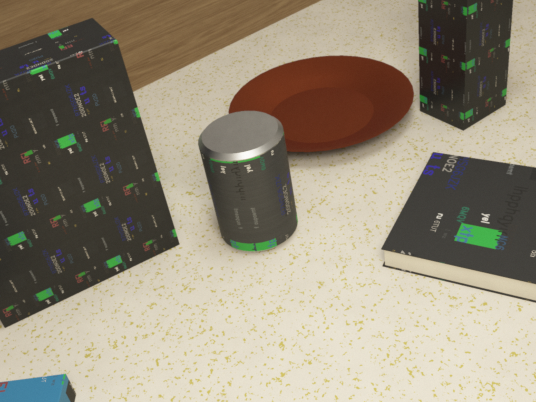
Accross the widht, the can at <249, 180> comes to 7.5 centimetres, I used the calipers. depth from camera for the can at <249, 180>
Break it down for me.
Physical size ≈ 7.5 cm (given)
Endpoints: (209, 191), (289, 171)
Size in pixels = √((289 - 209)² + (191 - 171)²) = 82 px
Focal length ≈ 680 px
Distance from the camera = focal length · physical size / size in pixels = 680 · 7.5 / 82 = 62.2 cm
